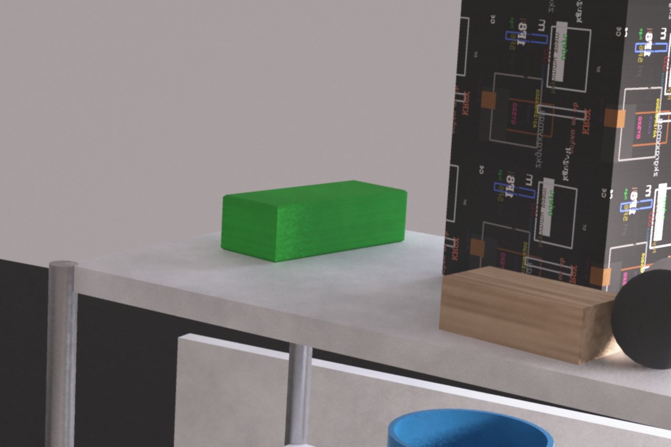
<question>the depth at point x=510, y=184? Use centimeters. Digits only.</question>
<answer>76.2</answer>
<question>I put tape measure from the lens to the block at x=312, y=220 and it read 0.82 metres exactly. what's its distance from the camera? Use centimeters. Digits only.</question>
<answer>82</answer>
